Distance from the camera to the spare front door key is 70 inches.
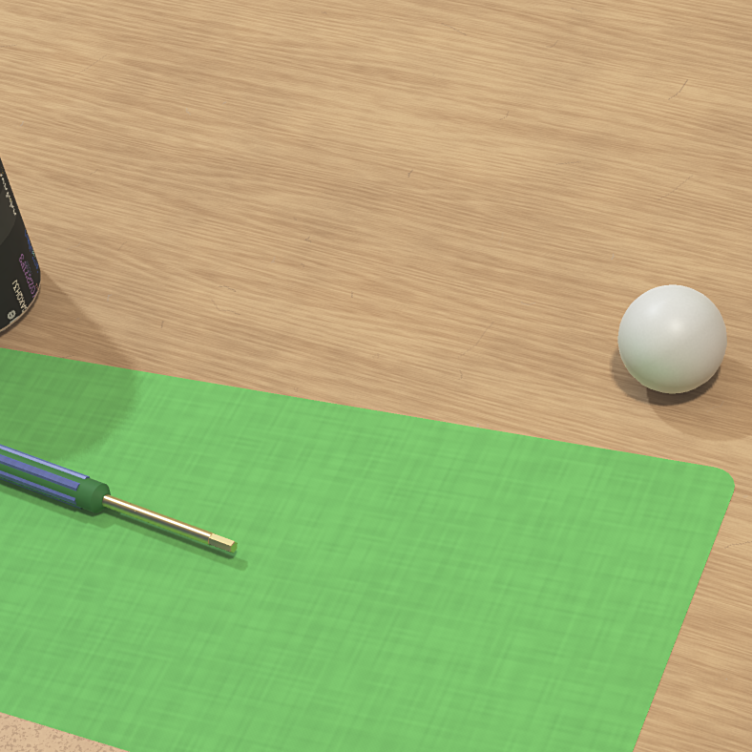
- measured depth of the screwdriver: 36.3 inches
